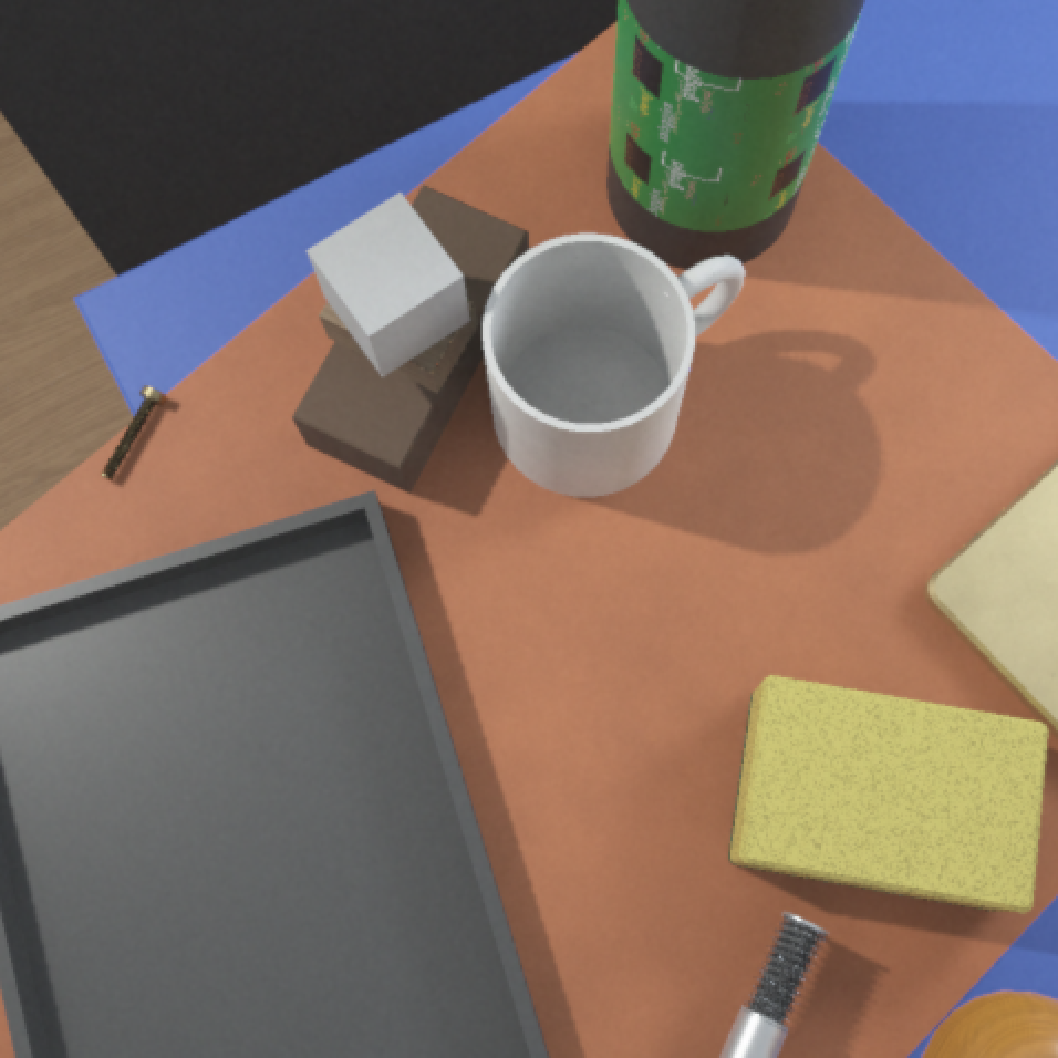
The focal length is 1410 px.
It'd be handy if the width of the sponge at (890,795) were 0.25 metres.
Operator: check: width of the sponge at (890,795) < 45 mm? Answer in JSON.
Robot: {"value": false}
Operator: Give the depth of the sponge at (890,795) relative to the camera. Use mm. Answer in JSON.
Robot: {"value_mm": 540}
